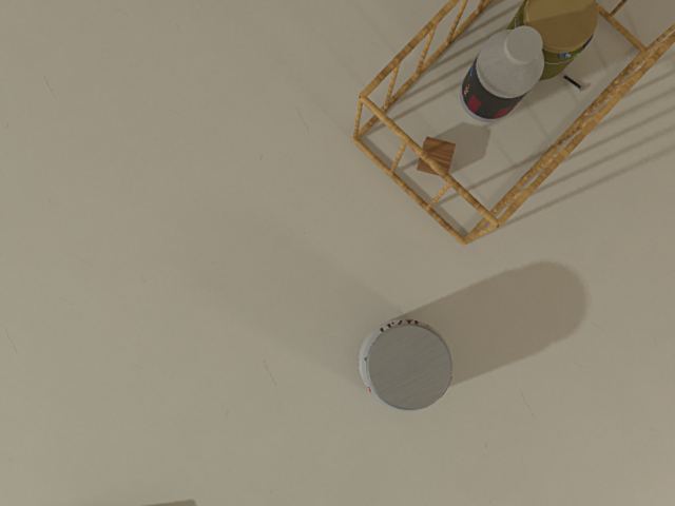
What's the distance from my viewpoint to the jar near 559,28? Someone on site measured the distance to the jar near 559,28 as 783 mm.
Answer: 783 mm, going by the figure you gave.
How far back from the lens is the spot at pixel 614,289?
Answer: 867 mm from the camera.
